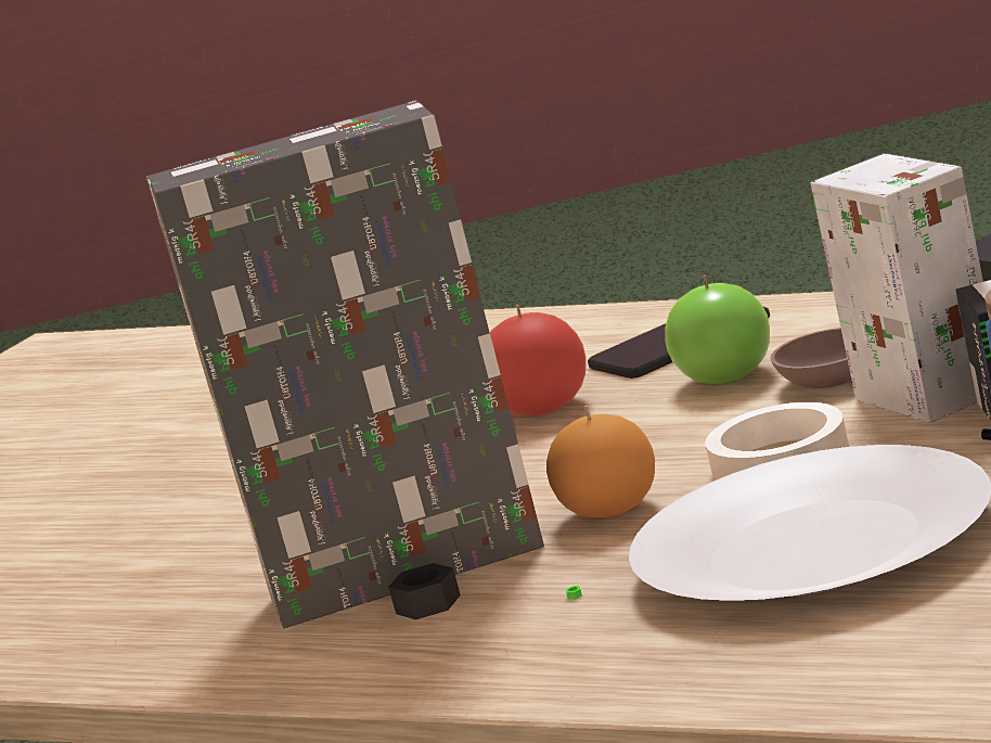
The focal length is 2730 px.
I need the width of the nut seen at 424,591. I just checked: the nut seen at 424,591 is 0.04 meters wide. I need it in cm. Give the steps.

Actual size = 4.0 cm (your figure)
Answer: 4.0 cm
